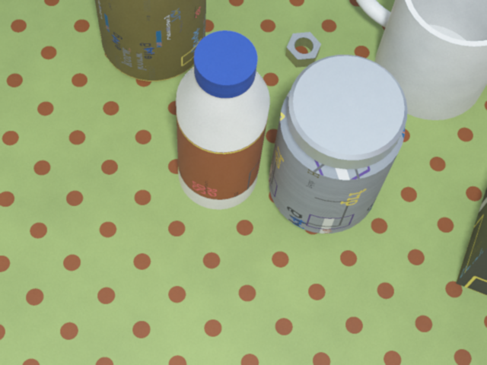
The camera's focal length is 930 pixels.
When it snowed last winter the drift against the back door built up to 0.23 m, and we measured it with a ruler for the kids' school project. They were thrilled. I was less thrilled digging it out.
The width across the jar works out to 0.063 m.
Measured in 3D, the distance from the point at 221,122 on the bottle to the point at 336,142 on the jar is 0.057 m.
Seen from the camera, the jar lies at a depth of 0.455 m.
